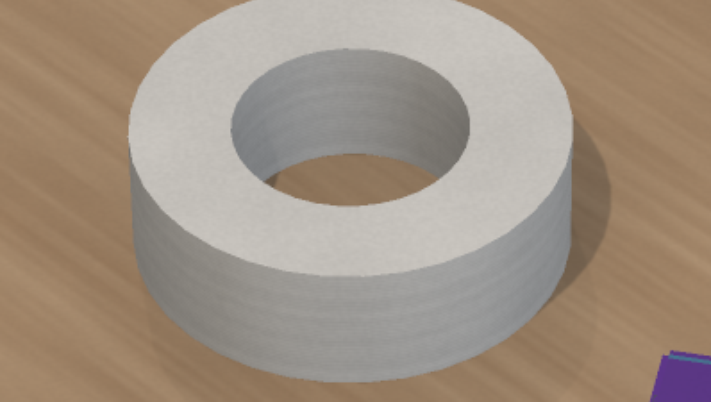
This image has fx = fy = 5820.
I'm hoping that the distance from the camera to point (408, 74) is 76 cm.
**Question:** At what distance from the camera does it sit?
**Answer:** 78.8 cm

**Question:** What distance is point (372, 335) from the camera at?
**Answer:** 76.1 cm

